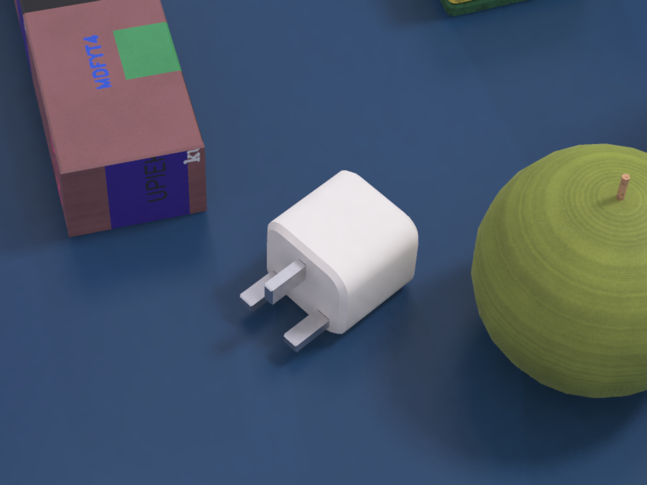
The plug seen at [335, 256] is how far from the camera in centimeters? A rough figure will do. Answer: 56 cm
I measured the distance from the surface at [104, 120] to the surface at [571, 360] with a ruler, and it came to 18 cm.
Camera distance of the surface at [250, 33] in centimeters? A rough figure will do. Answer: 66 cm
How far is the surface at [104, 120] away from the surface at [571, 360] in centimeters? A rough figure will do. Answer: 18 cm
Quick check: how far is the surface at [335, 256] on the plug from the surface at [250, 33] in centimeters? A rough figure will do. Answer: 14 cm
